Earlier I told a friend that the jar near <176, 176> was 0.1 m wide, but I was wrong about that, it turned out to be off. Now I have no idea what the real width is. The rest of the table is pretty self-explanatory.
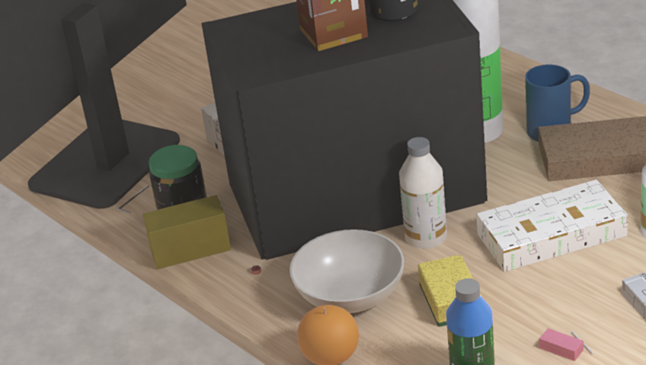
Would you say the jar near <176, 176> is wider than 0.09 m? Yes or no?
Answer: No
